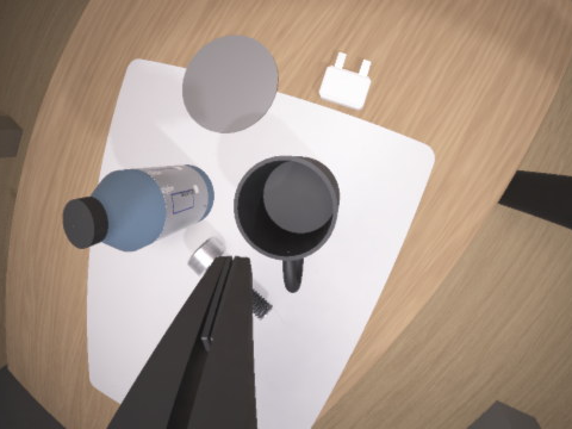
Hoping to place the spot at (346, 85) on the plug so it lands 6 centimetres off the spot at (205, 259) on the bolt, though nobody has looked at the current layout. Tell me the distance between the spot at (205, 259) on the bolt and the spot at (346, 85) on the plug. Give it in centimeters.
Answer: 19 centimetres
